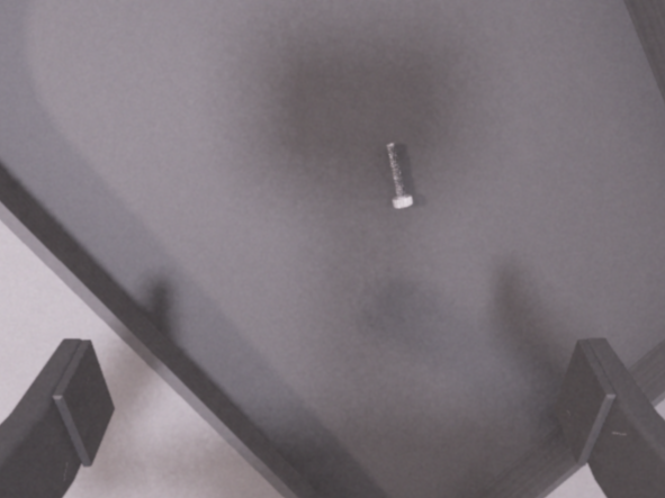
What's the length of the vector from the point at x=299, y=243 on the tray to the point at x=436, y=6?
96 millimetres

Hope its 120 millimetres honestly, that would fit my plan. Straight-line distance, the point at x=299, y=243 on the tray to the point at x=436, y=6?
96 millimetres

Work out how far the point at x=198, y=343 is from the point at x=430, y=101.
123 millimetres

